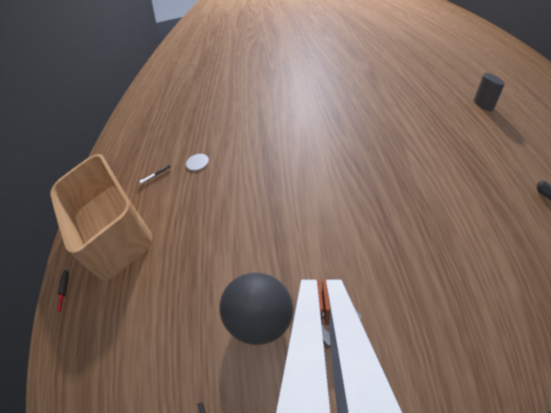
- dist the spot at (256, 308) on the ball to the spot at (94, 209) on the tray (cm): 18.9
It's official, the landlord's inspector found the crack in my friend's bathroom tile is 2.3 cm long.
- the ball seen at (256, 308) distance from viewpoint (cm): 13.1
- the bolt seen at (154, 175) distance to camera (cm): 24.5
